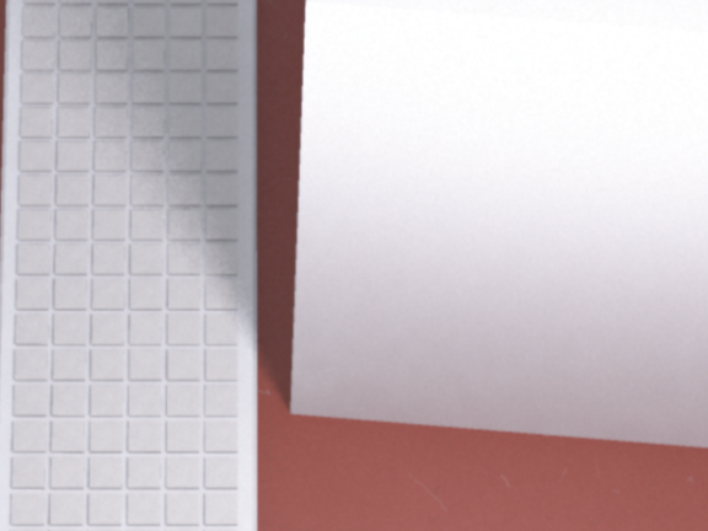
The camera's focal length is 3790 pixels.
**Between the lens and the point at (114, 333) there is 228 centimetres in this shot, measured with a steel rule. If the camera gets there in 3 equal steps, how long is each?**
76 centimetres

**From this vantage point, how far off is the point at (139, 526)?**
224 centimetres

